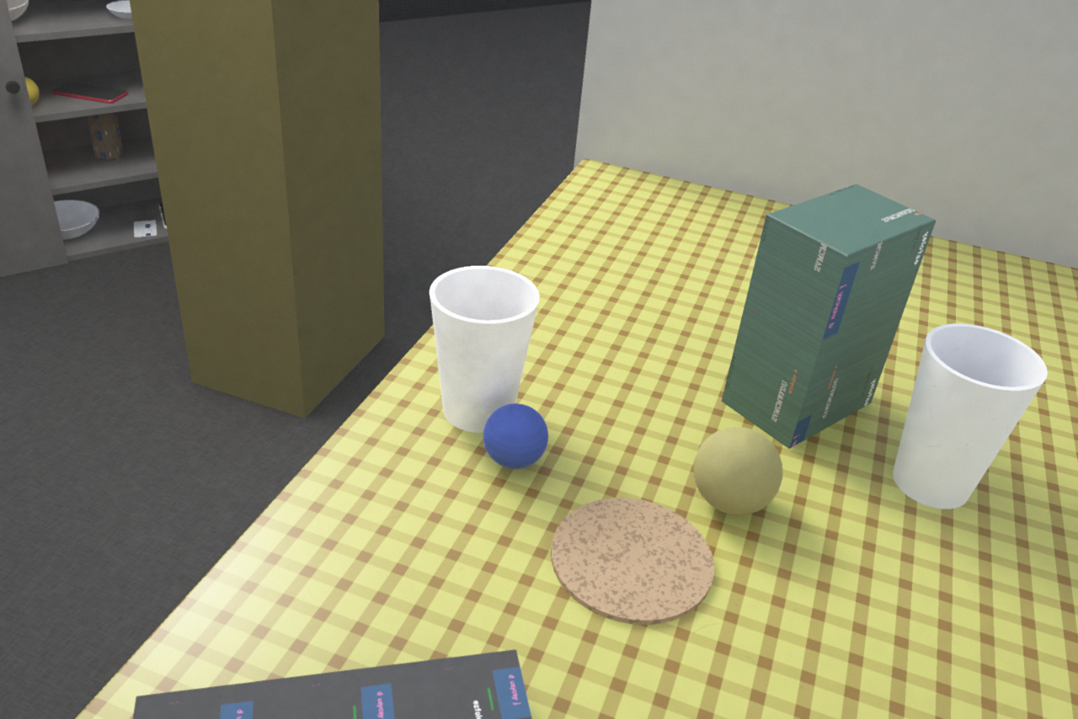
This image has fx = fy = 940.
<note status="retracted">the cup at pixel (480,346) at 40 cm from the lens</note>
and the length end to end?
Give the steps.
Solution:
Distance ≈ 63.7 cm
Opposite edges: (481, 266), (497, 408)
Apparent size = √((497 - 481)² + (408 - 266)²) = 143 px
Actual size = distance × apparent size / focal length = 63.7 × 143 / 940 = 9.7 cm
